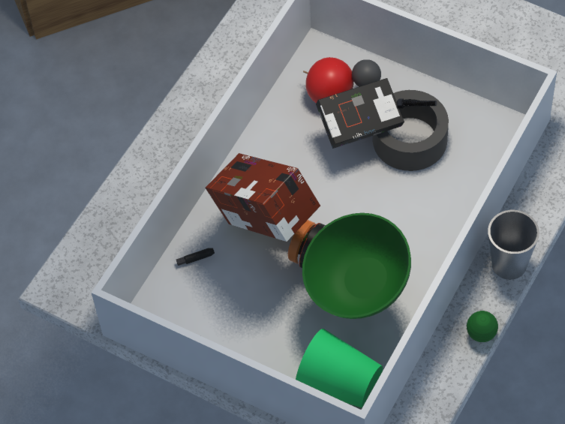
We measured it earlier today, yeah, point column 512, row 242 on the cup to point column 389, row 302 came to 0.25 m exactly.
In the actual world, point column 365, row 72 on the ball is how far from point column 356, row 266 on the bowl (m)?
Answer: 0.32 m
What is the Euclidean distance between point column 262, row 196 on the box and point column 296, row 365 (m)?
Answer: 0.24 m
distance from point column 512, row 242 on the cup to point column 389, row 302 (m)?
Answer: 0.25 m
